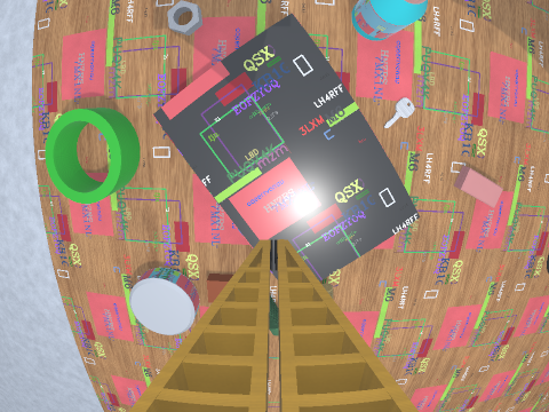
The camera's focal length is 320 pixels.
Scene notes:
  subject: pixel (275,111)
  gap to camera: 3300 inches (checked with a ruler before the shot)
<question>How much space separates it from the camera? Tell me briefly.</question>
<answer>It looks closer to 11.7 inches, so I'd double-check that 3300 inches.</answer>
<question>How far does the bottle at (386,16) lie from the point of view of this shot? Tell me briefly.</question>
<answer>Maybe 8.7 inches.</answer>
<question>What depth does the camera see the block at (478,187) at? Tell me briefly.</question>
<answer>I'd estimate 12.7 inches.</answer>
